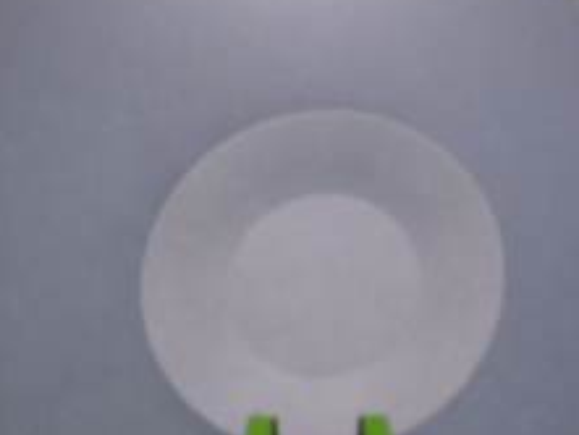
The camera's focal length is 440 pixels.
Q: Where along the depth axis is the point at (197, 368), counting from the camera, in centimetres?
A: Around 19.3 cm
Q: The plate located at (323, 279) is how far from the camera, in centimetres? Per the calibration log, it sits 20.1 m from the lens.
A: It looks closer to 20.1 cm, so I'd double-check that 20.1 m.
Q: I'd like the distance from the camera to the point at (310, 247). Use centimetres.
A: Around 19.8 cm
